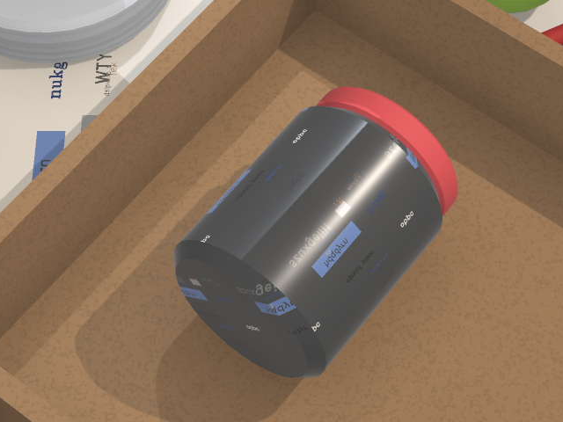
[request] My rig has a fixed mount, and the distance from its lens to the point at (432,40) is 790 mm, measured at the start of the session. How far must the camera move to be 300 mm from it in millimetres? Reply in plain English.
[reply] That comes to 490 mm.
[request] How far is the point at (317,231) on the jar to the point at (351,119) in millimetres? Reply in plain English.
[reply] Measured point to point, the point at (317,231) on the jar and the point at (351,119) are 60 mm apart.
